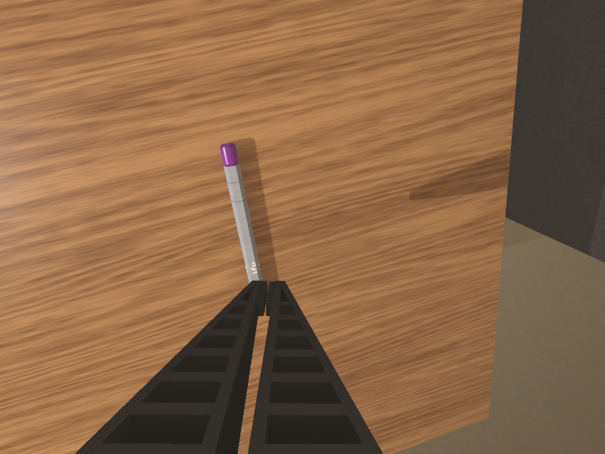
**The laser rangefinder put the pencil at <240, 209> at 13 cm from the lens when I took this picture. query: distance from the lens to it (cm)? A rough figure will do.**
13

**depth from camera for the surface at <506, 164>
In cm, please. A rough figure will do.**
16

